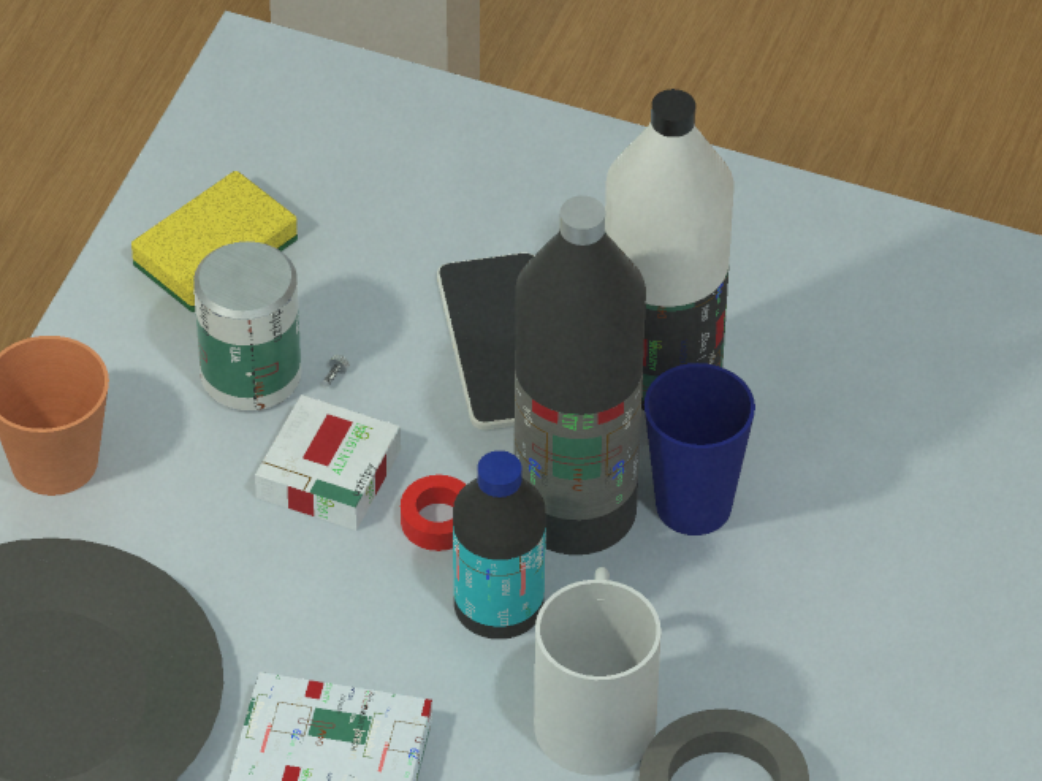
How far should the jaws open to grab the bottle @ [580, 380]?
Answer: about 0.3 feet
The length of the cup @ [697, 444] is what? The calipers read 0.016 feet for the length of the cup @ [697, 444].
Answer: 0.016 feet can't be right. It looks like about 0.4 feet.
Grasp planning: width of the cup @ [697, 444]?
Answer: about 0.2 feet
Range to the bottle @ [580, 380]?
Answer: about 9.7 feet
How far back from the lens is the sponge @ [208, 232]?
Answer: about 10.8 feet
